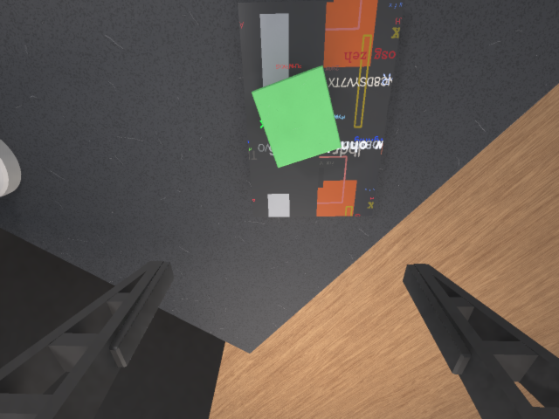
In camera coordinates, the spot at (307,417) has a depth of 2121 millimeters.
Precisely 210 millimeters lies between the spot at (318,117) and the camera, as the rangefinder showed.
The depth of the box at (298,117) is 210 millimeters.
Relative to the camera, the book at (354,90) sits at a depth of 257 millimeters.
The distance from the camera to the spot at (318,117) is 210 millimeters.
